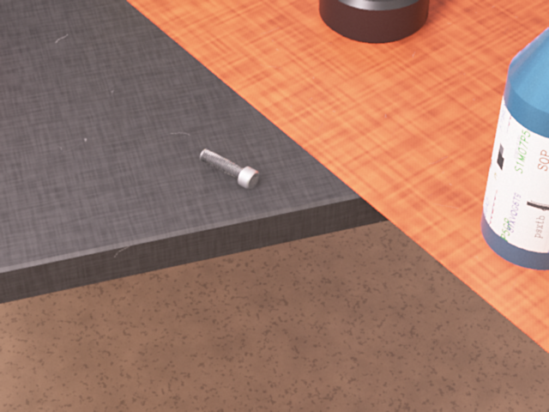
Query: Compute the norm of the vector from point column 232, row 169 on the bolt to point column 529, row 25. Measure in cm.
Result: 26.1 cm
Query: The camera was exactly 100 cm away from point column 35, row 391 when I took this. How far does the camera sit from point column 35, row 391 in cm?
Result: 100 cm
